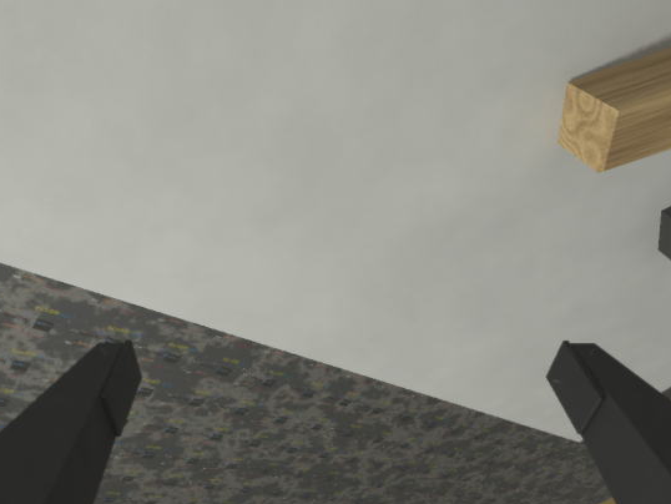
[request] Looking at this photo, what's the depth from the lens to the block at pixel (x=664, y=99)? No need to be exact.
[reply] 19 cm
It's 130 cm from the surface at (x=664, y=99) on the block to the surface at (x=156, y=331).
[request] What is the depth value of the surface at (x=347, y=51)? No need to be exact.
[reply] 16 cm
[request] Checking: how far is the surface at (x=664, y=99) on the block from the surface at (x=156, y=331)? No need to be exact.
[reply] 130 cm
